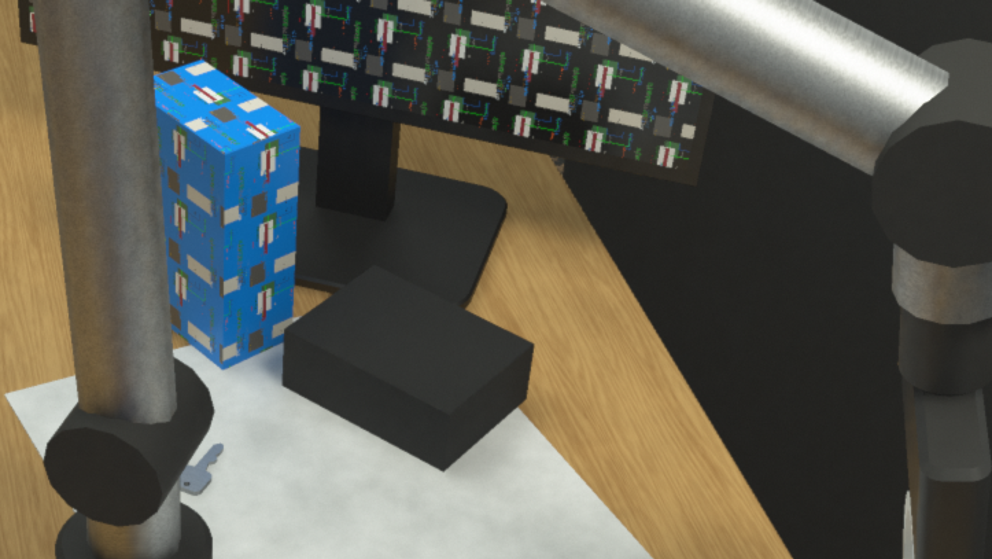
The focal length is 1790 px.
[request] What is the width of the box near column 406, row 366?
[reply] 14.8 cm
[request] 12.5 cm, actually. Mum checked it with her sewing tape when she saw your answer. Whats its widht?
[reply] 12.5 cm
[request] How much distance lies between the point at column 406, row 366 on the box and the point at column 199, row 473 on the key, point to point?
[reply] 12.5 cm
